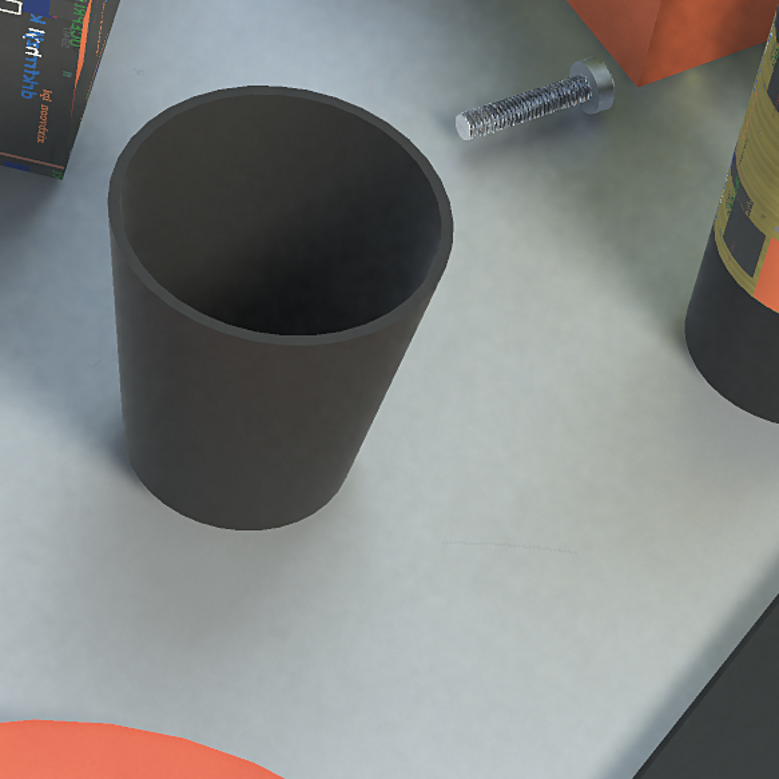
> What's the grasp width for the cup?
7.9 cm
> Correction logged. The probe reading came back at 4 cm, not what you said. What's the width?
4 cm
